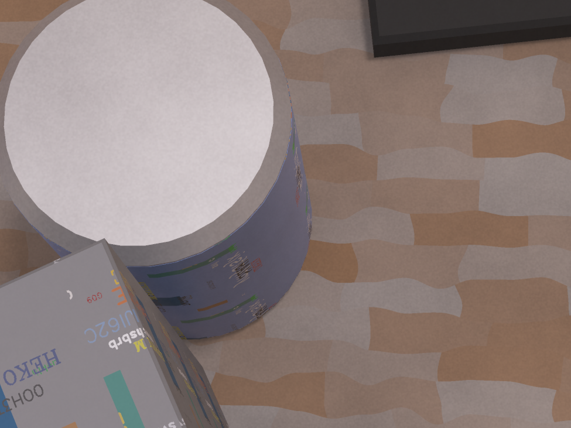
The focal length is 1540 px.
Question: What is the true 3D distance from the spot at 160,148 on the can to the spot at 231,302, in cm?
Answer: 7.2 centimetres.

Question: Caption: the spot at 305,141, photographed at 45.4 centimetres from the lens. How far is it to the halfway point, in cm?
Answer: 22.7 centimetres.

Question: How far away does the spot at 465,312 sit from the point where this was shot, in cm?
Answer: 43.8 centimetres.

